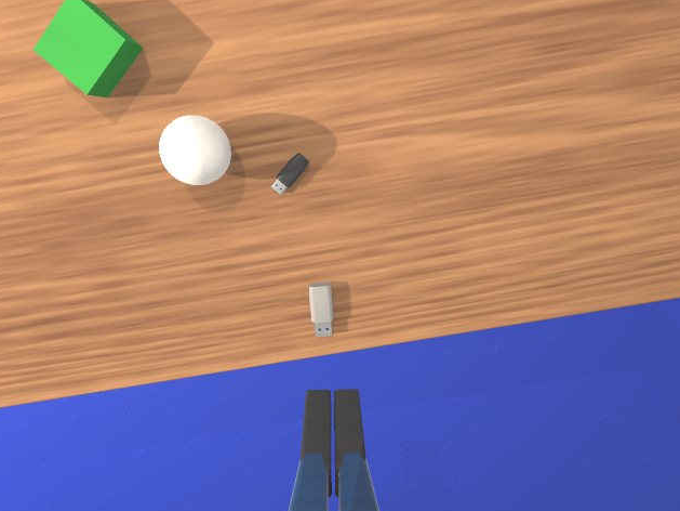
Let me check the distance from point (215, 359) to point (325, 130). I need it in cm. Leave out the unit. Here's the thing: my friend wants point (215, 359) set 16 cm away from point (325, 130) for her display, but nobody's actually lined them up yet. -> 18.6
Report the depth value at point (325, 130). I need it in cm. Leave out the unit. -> 24.2
